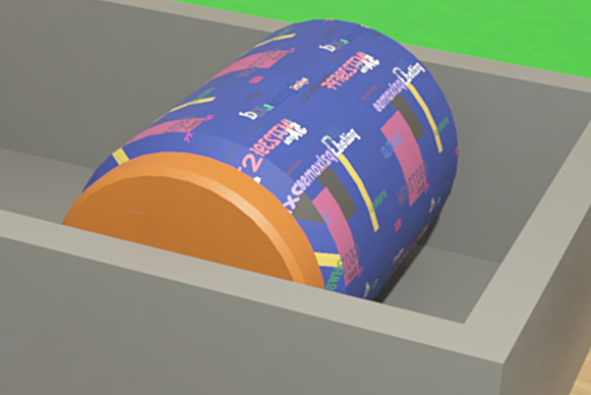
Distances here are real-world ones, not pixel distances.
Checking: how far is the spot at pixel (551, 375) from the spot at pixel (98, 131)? 23.8 centimeters
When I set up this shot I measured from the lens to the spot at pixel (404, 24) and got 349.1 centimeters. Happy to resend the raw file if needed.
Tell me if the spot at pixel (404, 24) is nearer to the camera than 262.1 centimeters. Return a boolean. false
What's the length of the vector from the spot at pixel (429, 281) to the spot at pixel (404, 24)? 297.2 centimeters
